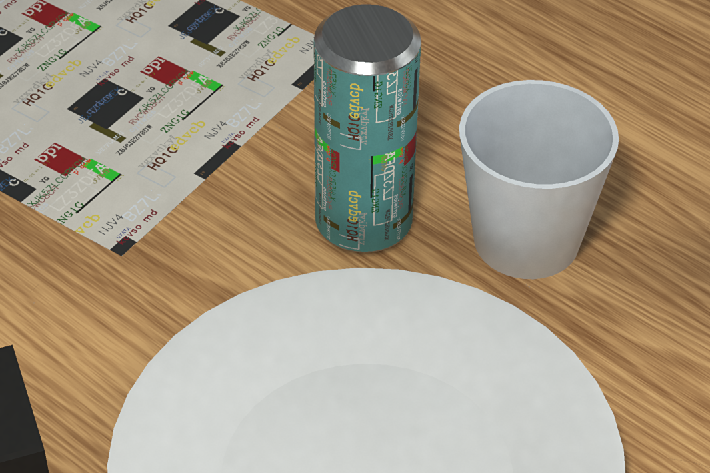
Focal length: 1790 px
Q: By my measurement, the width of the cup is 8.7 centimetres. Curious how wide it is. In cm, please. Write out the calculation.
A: True size = 8.7 cm (given)
Answer: 8.7 cm
